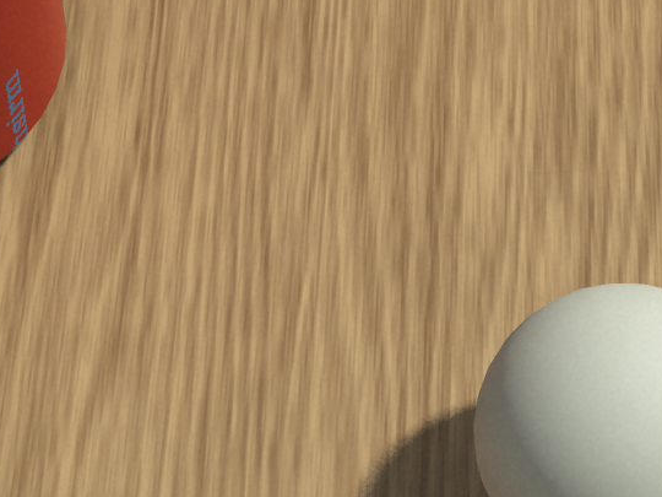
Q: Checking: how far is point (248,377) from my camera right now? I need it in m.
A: It's roughly 0.426 m from the lens.
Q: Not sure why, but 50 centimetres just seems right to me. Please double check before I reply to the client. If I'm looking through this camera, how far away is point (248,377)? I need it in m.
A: It's roughly 0.426 m from the lens.
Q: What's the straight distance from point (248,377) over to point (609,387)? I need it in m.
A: I get 0.083 m.
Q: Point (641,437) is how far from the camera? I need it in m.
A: Around 0.367 m.
